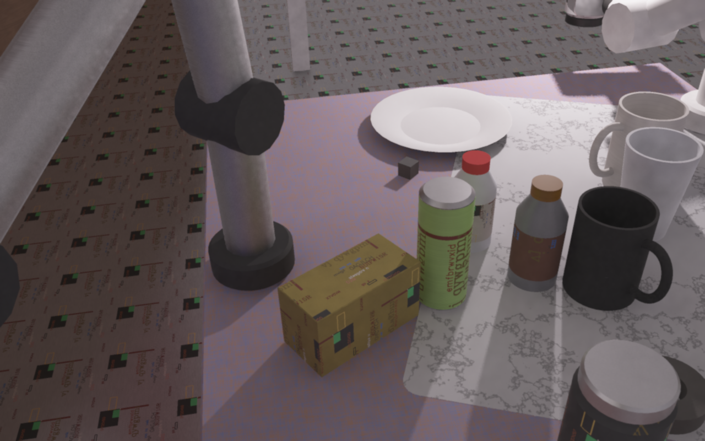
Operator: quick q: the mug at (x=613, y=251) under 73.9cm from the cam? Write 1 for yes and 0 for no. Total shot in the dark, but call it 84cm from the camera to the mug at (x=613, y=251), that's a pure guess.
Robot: 1
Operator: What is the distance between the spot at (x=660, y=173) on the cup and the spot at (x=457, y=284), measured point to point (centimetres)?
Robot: Roughly 25cm
